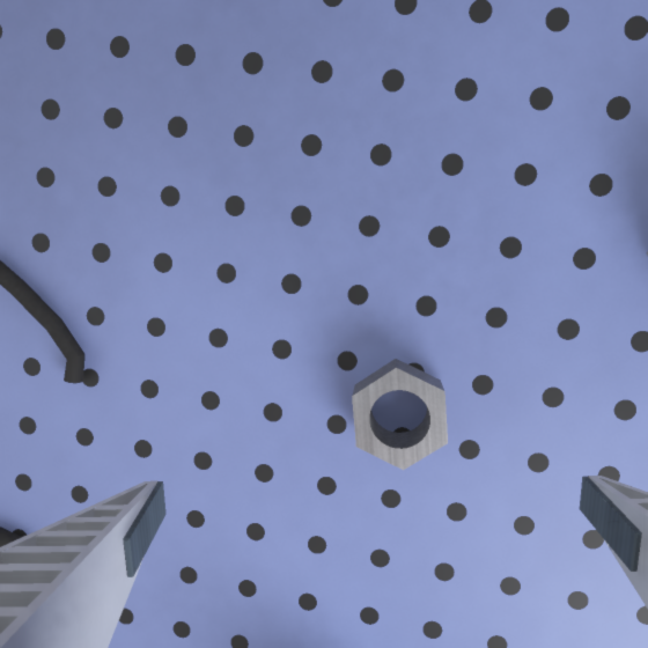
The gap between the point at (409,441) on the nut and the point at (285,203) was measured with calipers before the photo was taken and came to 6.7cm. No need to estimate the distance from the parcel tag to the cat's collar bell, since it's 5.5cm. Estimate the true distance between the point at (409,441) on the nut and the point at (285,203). 6.7cm
